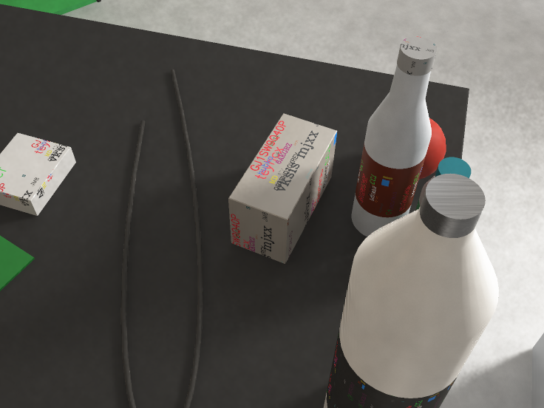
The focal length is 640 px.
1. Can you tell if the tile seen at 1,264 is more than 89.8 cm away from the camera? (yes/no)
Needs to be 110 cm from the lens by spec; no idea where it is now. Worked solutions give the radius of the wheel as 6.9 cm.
no
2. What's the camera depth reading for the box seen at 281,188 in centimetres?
62.9 cm
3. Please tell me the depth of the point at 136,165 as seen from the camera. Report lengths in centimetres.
74.2 cm
